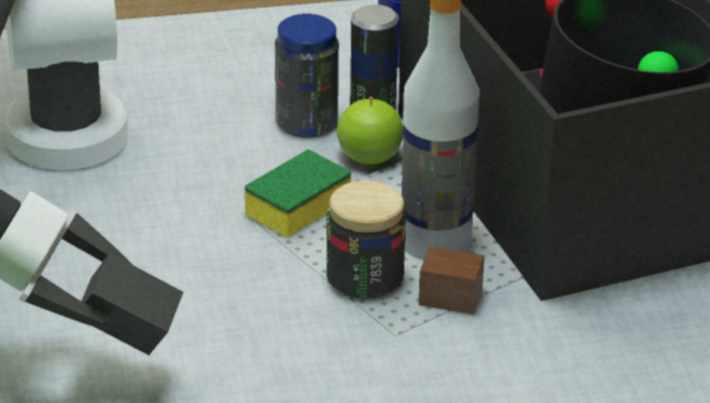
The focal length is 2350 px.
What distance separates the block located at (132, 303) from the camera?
7 ft
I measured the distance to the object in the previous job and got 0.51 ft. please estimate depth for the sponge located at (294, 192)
8 ft
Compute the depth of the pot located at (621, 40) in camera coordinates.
8 ft
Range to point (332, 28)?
9 ft
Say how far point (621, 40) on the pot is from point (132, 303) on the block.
2 ft
